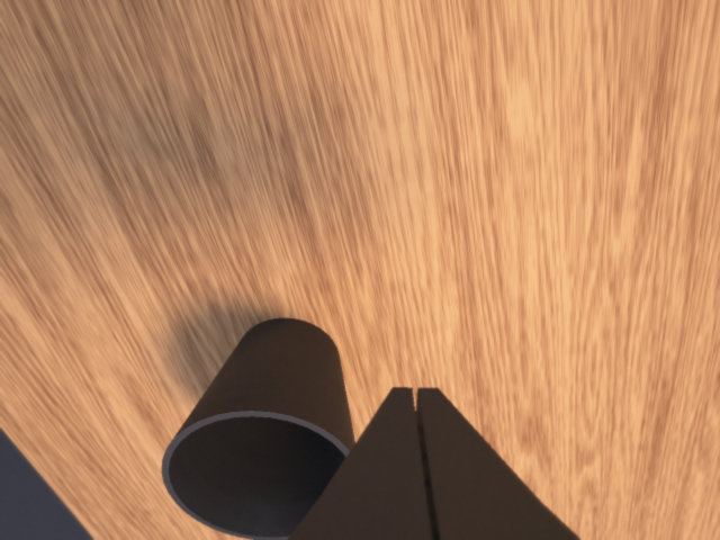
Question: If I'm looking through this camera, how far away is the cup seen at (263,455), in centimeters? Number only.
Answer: 24.6

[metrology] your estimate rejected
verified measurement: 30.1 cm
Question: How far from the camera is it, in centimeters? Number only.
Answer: 30.1

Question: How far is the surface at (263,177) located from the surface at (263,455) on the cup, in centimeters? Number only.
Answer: 17.9

